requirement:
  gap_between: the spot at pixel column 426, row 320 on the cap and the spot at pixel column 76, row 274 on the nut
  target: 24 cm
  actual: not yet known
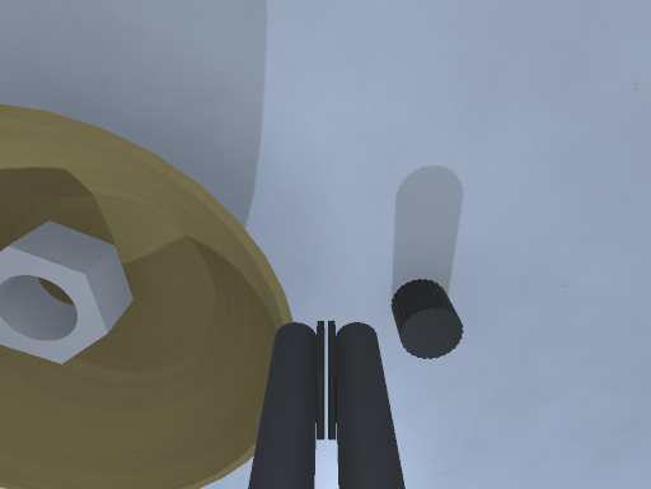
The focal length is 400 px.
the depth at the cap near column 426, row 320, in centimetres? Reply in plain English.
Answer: The distance from the camera to the cap near column 426, row 320 is 13.8 cm.
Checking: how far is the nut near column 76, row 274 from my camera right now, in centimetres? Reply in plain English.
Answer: The nut near column 76, row 274 sits 12.2 cm from the camera.
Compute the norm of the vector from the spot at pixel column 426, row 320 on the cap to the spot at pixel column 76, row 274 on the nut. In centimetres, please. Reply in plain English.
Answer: Measured point to point, the spot at pixel column 426, row 320 on the cap and the spot at pixel column 76, row 274 on the nut are 11.2 cm apart.
